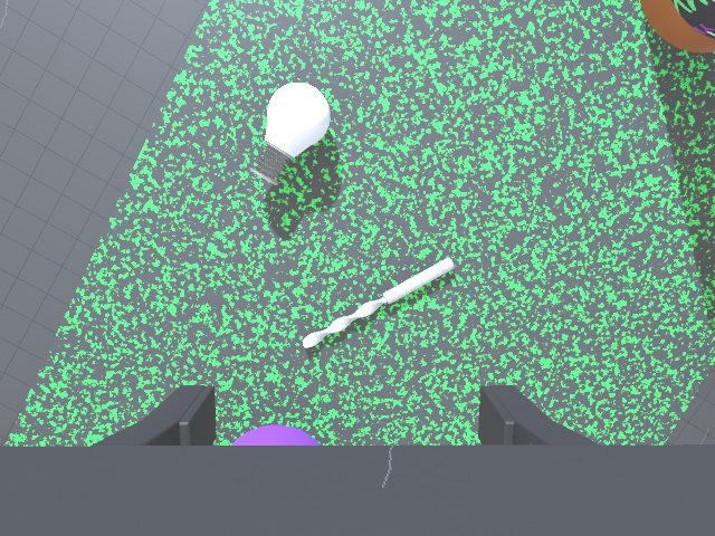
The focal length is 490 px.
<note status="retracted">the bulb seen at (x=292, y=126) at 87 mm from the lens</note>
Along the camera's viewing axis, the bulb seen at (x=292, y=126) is 168 mm out.
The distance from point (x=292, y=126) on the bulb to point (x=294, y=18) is 47 mm.
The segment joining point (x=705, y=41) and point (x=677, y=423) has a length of 160 mm.
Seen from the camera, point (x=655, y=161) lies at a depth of 200 mm.
